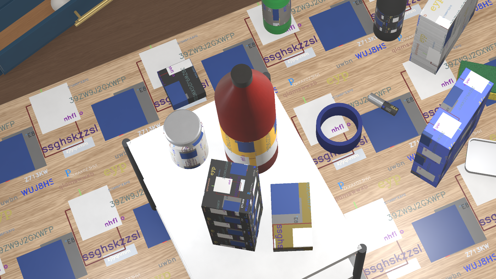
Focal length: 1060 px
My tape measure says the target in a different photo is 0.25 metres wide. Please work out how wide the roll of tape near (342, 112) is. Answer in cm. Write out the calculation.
Distance ≈ 212.0 cm
Edges: (316, 128), (361, 128)
Apparent size = 361 - 316 = 45 px
True size = distance · apparent size / focal length = 212.0 · 45 / 1060 = 9.0 cm
